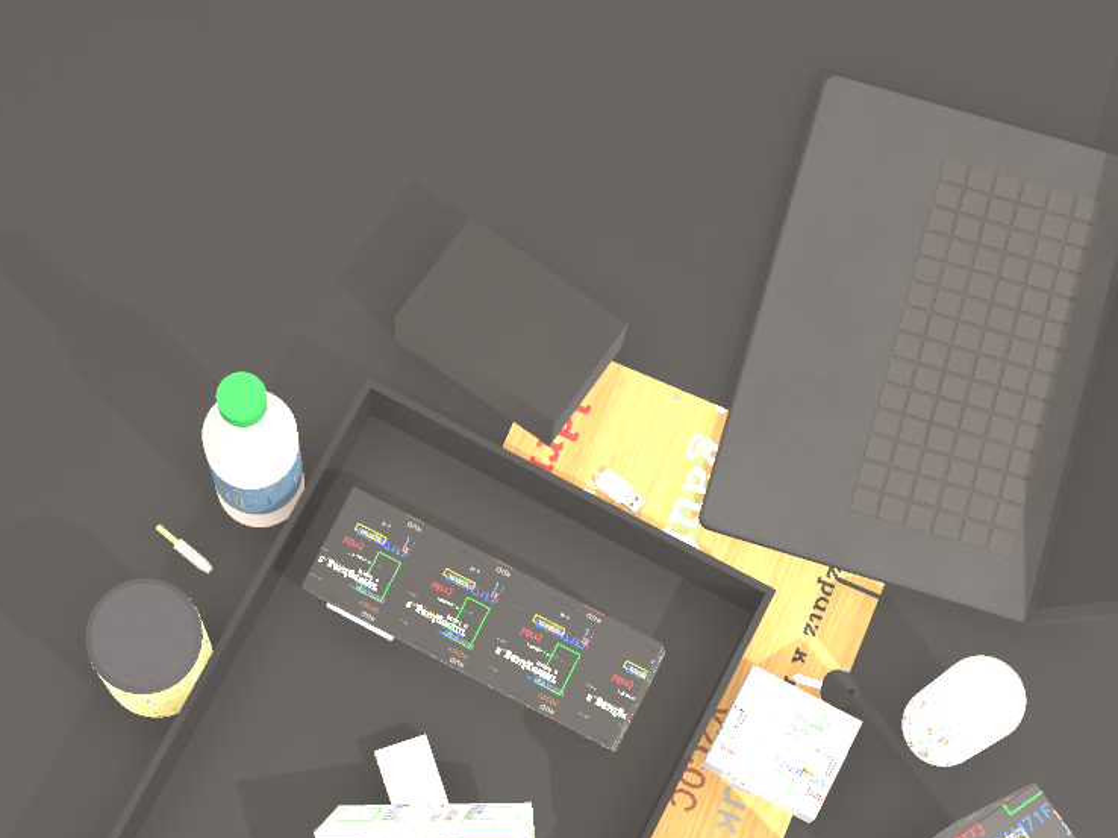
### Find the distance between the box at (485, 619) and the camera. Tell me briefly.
Maybe 1.65 m.

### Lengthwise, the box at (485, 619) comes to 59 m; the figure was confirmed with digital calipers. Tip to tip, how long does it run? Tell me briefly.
I think there's been a mix-up: it looks like 0.22 m, not 59 m.

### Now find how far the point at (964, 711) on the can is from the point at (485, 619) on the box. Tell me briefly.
roughly 0.3 m

